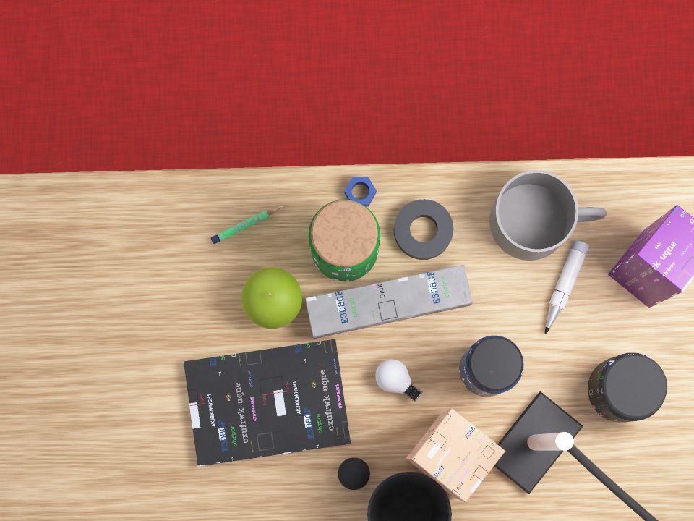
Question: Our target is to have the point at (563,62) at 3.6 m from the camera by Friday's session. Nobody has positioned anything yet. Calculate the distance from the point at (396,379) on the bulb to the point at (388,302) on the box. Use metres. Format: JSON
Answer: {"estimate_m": 0.09}

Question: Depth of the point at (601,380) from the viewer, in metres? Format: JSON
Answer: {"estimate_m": 1.79}

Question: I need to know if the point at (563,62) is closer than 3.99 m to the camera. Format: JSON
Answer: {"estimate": true}

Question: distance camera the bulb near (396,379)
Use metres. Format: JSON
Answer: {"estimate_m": 1.85}

